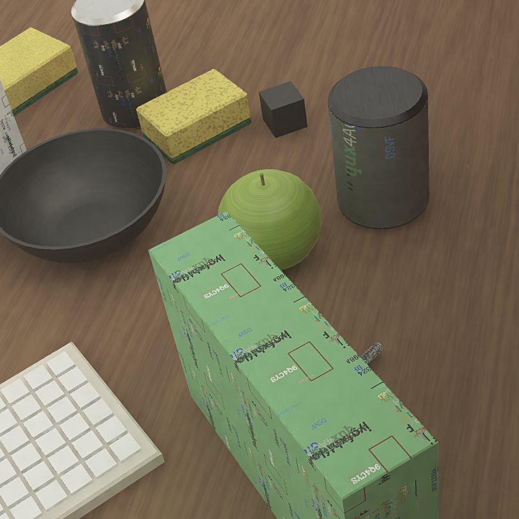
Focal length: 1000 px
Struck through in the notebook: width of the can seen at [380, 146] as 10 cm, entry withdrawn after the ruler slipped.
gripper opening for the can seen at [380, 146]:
7 cm.
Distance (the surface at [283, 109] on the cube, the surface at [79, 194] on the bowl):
20 cm.
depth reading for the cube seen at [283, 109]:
88 cm.
